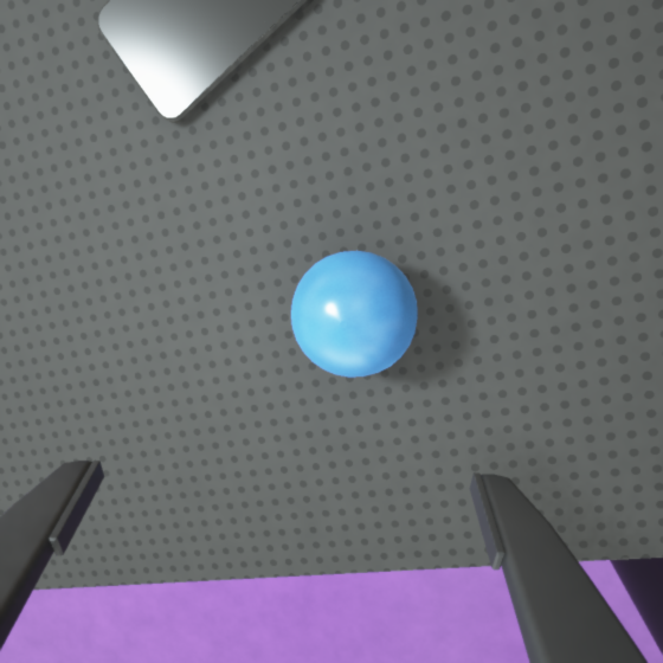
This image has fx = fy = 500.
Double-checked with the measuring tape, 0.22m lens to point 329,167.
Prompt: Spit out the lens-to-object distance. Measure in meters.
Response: 0.22m

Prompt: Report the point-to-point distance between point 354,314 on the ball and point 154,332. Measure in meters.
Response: 0.12m

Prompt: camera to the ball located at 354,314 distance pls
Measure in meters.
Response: 0.18m

